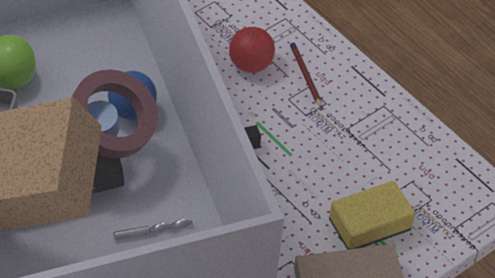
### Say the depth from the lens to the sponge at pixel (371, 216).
I'd estimate 1.74 m.

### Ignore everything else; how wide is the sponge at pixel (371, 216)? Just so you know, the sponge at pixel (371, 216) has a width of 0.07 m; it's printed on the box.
0.07 m wide.

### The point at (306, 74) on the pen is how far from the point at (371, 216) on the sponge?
Straight line: 0.29 m.

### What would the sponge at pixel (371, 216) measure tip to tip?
0.1 m.

